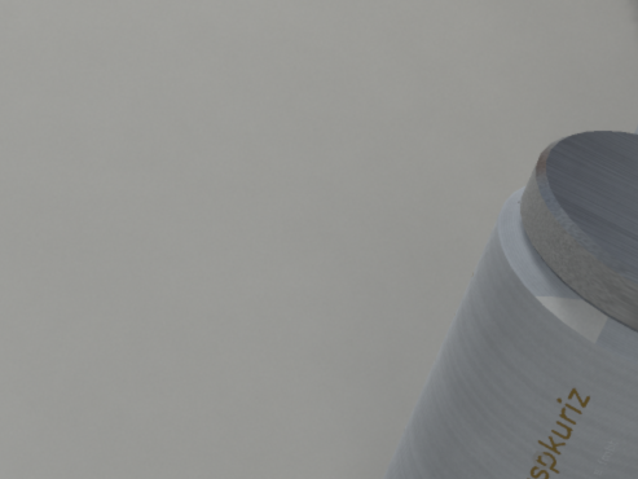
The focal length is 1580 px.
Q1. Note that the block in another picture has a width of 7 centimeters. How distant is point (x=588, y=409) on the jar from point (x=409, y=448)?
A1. 7.1 centimeters.

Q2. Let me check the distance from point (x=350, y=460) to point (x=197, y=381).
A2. 5.7 centimeters.

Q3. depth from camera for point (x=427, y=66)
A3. 76.8 centimeters.

